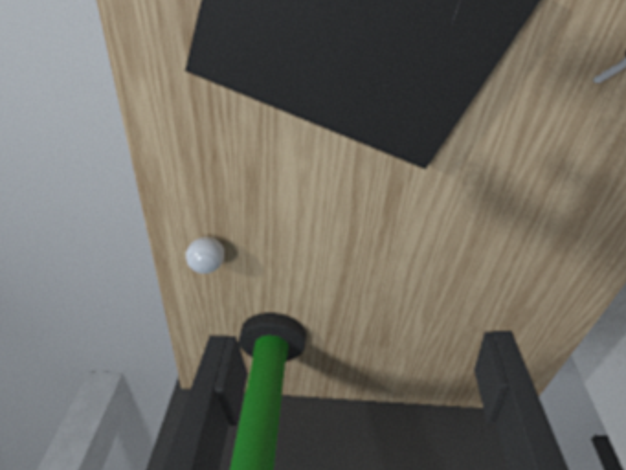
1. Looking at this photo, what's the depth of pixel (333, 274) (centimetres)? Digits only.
52.3
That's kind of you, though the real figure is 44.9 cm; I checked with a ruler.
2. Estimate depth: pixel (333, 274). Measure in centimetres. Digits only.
44.9
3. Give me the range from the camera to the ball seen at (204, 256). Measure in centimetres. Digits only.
40.1
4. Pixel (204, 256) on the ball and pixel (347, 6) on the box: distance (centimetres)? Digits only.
24.6
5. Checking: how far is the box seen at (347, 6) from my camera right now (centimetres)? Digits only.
25.6
